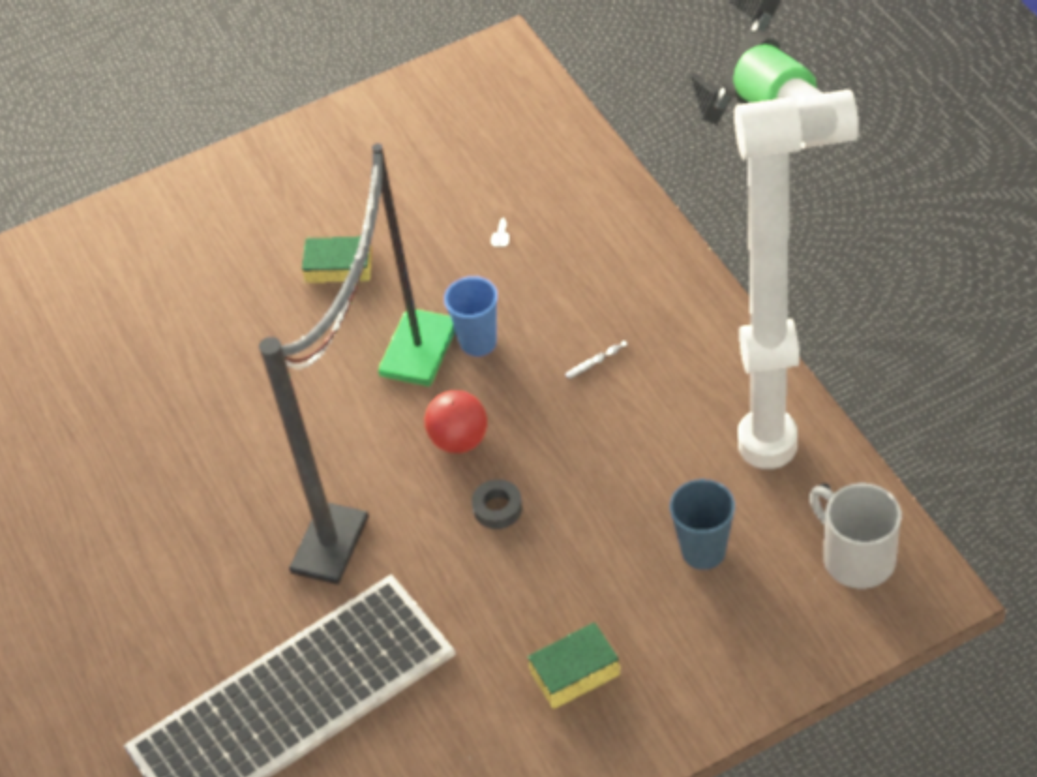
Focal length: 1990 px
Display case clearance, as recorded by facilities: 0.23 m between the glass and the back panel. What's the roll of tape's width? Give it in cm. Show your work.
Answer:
Distance ≈ 235.9 cm
Edge pixels: (472, 509), (520, 499)
Size in pixels = √((520 − 472)² + (509 − 499)²) = 49 px
Real size = distance × size in pixels ÷ focal length = 235.9 × 49 ÷ 1990 = 5.8 cm
